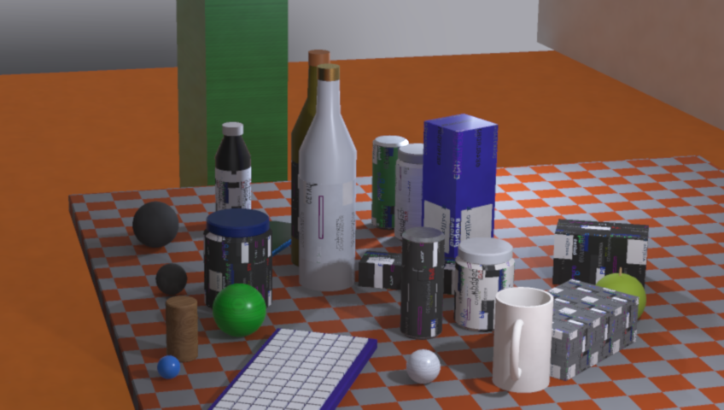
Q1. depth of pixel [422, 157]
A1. Roughly 2.44 metres.

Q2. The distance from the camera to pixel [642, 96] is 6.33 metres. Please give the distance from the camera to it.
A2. That's given as 6.33 metres.

